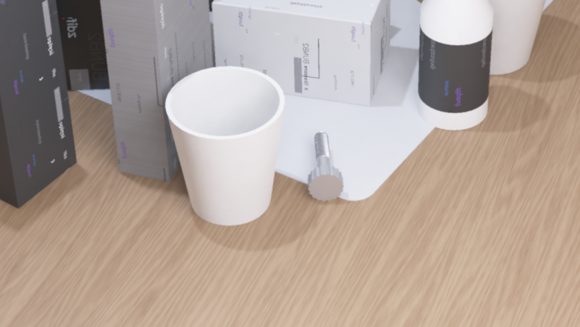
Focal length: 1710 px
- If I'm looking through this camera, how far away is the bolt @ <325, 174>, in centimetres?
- 114.2 centimeters
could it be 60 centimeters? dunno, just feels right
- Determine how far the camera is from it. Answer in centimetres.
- 114.2 centimeters
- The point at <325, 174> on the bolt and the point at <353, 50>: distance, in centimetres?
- 11 centimeters
